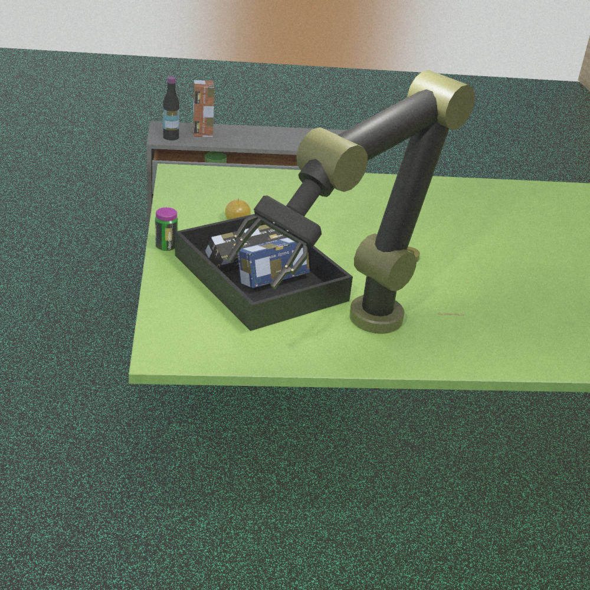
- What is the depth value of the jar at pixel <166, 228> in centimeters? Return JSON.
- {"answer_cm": 235}
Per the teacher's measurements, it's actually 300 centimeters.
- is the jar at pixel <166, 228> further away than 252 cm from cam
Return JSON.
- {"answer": true}
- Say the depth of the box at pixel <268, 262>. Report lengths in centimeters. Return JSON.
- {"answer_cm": 286}
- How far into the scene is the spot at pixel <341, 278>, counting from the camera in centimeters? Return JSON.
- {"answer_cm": 281}
